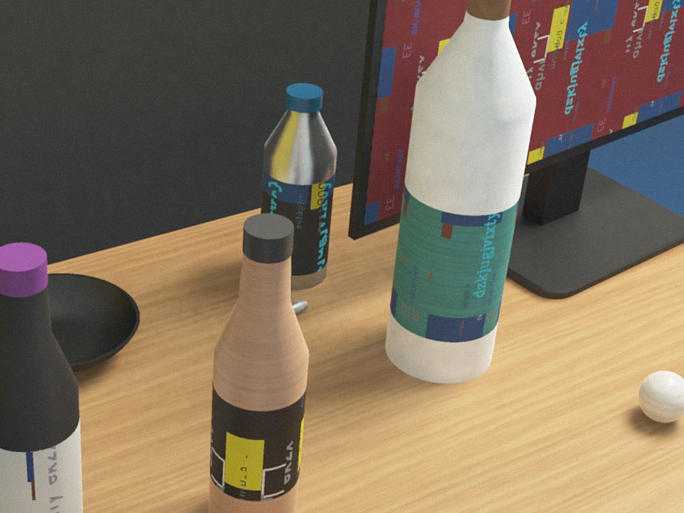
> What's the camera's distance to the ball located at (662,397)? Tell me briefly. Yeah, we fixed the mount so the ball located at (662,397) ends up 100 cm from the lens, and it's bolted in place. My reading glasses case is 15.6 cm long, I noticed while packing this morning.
That's 100 cm.
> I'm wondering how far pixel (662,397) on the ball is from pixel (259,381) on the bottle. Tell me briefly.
Straight line: 35.6 cm.
